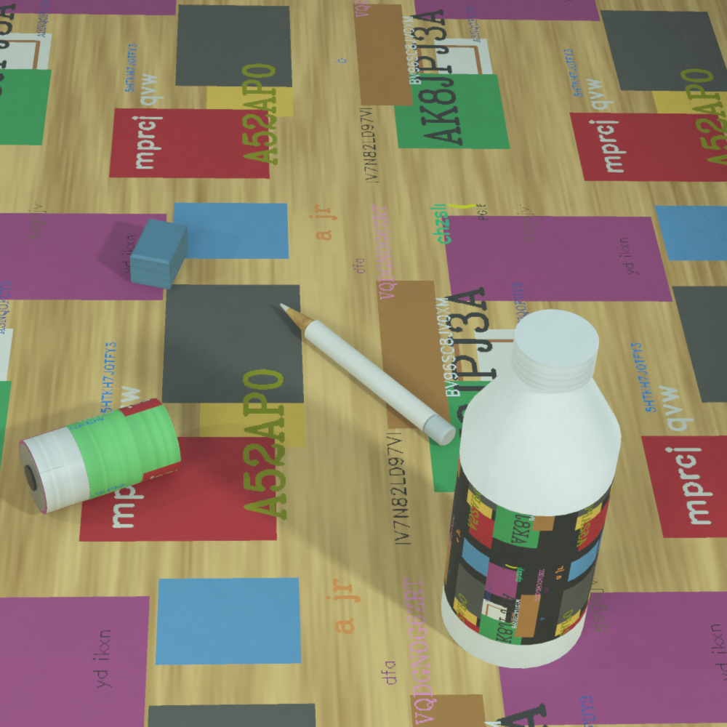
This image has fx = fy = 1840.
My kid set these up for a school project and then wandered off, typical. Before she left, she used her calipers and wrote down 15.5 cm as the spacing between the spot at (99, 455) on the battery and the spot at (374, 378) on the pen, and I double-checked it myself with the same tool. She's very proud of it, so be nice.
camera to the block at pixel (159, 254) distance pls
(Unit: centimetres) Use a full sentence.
Measured from the camera, the block at pixel (159, 254) is 98.9 cm away.
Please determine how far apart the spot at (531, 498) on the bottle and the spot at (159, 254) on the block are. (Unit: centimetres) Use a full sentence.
In the real scene, the spot at (531, 498) on the bottle and the spot at (159, 254) on the block are separated by 32 cm, point to point.
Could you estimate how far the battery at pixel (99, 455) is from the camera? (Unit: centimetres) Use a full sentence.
The battery at pixel (99, 455) sits 86.3 cm from the camera.
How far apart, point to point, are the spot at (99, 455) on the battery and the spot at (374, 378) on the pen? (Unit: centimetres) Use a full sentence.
Between the spot at (99, 455) on the battery and the spot at (374, 378) on the pen, the distance is 15.5 cm.
